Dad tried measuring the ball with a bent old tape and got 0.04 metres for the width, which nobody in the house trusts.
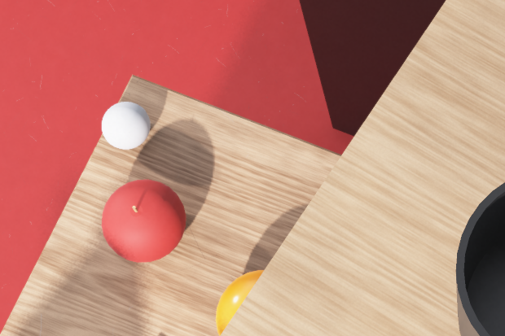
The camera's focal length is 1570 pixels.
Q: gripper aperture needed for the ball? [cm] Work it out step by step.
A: Depth ≈ 130.3 cm
Edge pixels: (109, 142), (143, 108)
Span in pixels = sqrt((143 - 109)^2 + (142 - 108)^2) = 48 px
Actual span = depth * span in pixels / focal length = 130.3 * 48 / 1570 = 4.0 cm
